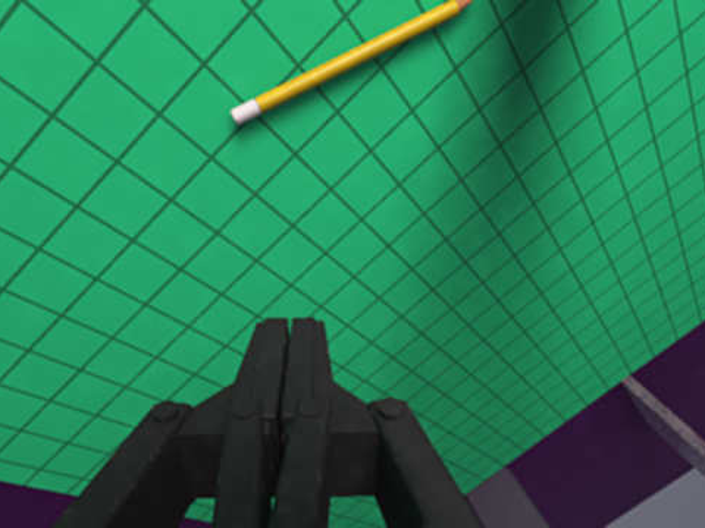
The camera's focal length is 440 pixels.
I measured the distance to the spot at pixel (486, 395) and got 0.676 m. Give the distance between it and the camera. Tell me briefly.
According to the information above, 0.676 m.
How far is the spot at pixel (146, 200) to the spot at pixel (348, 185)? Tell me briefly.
It comes to 0.167 m.
